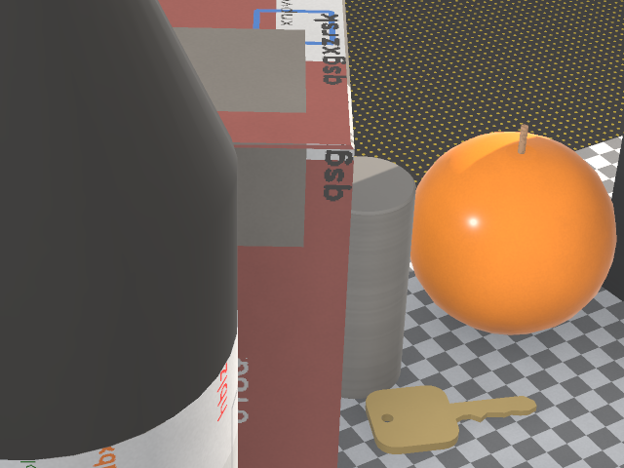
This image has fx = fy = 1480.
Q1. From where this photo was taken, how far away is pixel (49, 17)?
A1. About 8.9 in.

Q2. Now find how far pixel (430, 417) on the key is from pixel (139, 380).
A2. About 9.4 in.

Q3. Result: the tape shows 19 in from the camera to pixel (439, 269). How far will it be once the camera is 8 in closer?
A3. 11 in.

